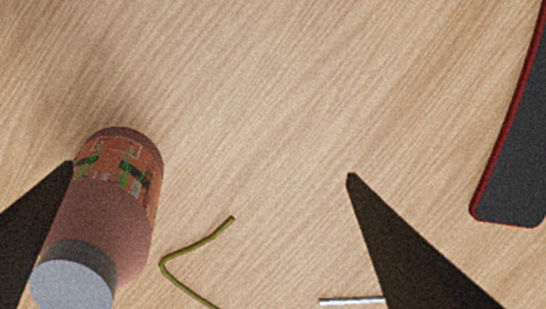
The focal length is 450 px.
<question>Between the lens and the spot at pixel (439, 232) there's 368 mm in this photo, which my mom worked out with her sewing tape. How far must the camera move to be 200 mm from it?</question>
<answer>That would be 168 mm.</answer>
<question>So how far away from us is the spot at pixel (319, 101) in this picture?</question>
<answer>The camera is 306 mm from the spot at pixel (319, 101).</answer>
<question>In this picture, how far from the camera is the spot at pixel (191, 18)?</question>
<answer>The depth is 272 mm.</answer>
